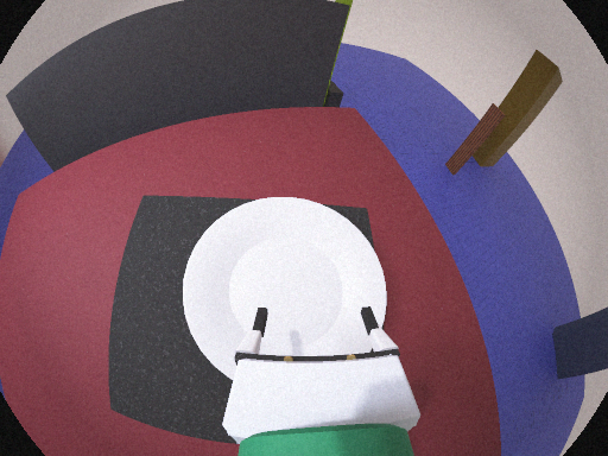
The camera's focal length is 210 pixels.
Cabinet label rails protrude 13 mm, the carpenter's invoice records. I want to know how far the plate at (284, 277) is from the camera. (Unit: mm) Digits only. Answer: 225
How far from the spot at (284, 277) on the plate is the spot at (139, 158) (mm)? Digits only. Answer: 313
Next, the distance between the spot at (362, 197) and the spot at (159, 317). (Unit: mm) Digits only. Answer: 305
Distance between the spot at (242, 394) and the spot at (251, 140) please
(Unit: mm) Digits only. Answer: 337
